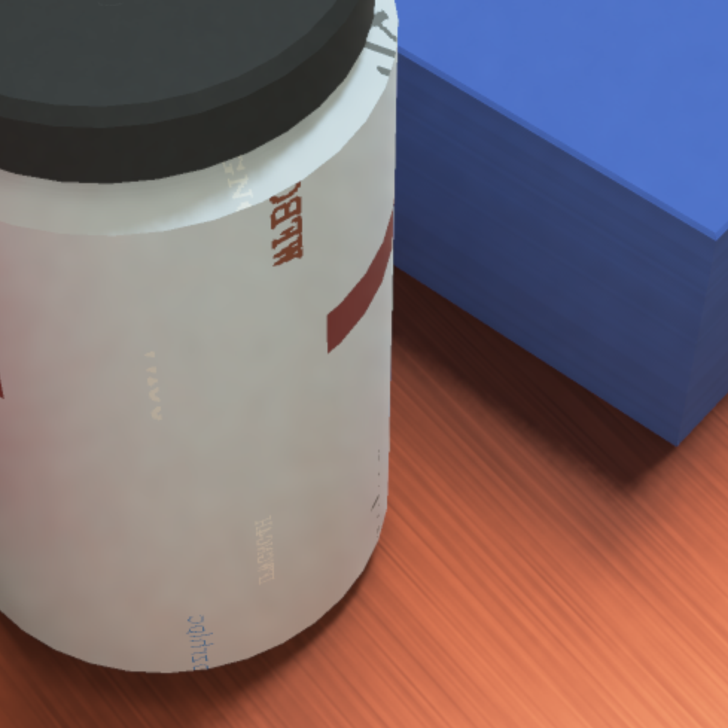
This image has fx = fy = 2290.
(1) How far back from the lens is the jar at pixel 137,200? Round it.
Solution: 31 cm
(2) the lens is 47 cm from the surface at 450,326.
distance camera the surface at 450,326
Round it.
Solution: 47 cm
